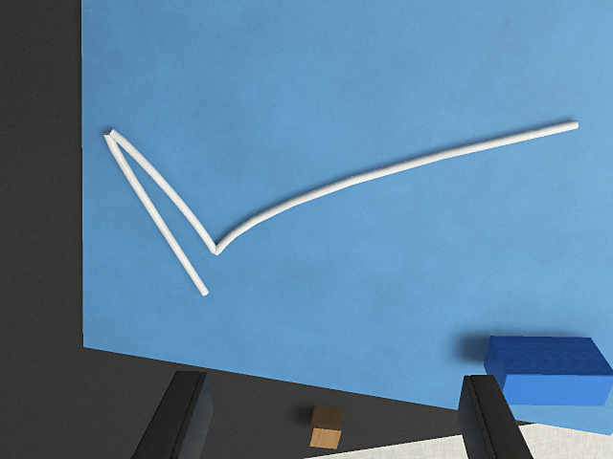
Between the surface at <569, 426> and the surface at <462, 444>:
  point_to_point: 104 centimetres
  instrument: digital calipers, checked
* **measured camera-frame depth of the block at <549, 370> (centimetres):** 41
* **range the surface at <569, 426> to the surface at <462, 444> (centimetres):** 104
